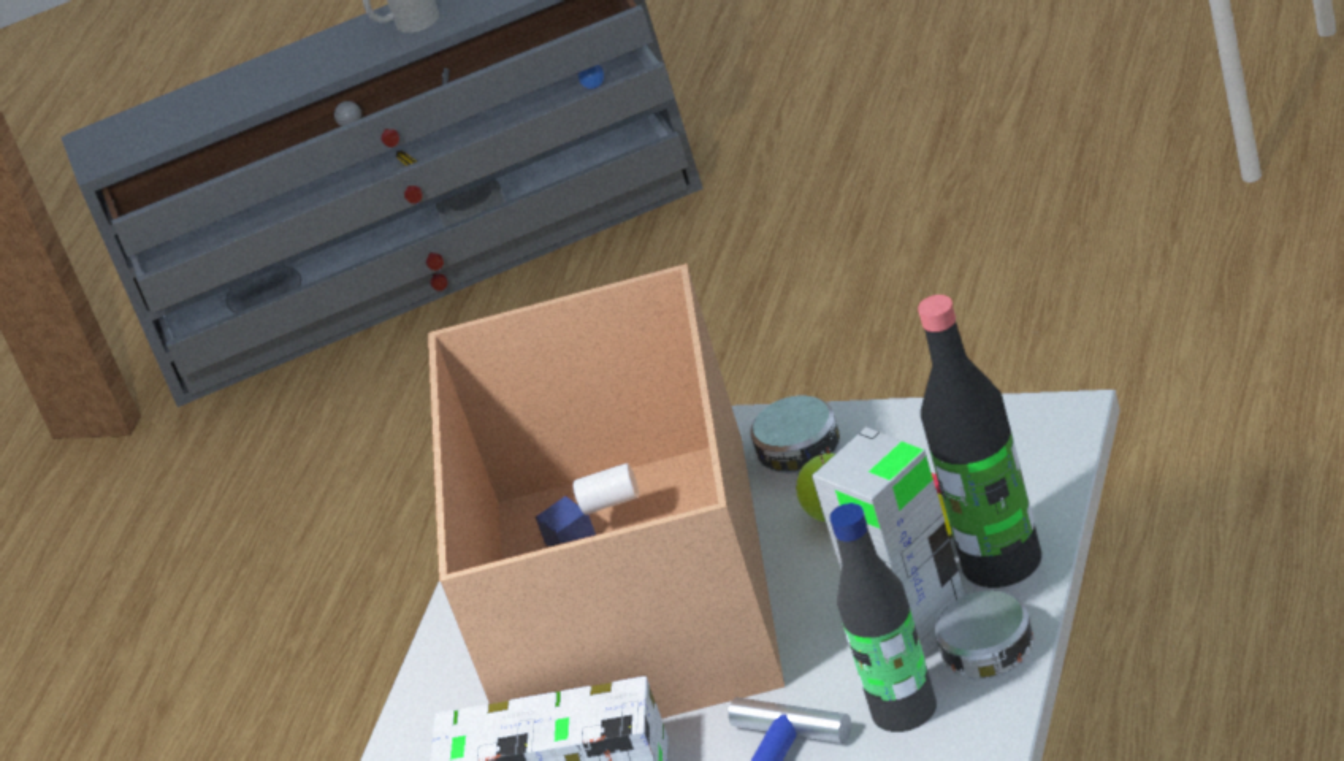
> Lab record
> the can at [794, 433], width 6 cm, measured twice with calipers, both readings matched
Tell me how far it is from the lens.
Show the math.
Real span ≈ 6.0 cm (your figure)
Edge pixels: (754, 447), (835, 420)
Span in pixels = √((835 − 754)² + (447 − 420)²) = 85 px
Focal length ≈ 3240 px
Distance from the camera = focal length × real span ÷ span in pixels = 3240 × 6.0 ÷ 85 = 228.7 cm
